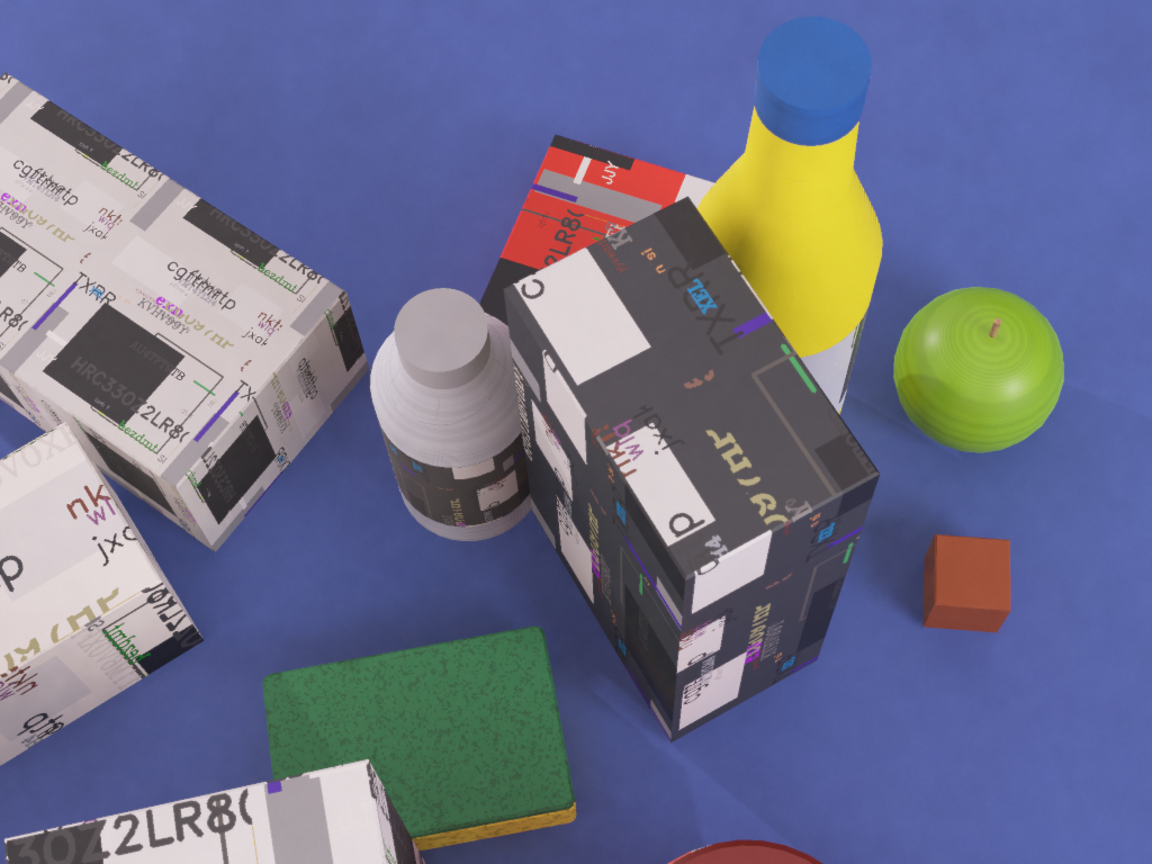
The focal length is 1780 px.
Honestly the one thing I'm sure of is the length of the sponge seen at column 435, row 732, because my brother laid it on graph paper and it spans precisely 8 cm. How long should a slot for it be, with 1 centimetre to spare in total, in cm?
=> 9
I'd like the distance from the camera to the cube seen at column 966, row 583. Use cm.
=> 50.7
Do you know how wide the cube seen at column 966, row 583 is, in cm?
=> 2.4
